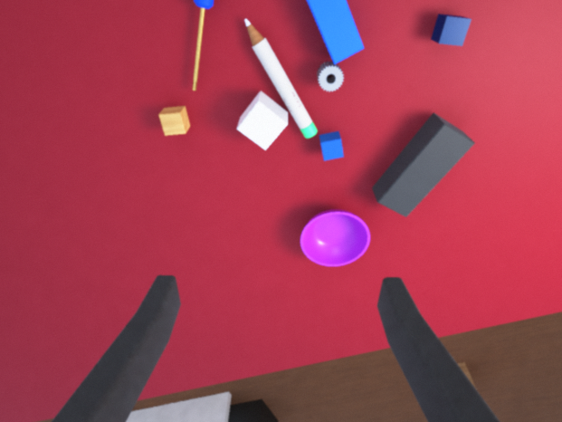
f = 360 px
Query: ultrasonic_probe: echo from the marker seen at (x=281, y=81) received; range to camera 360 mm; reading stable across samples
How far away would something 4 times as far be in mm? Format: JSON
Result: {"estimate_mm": 1440}
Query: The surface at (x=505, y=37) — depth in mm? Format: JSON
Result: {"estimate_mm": 348}
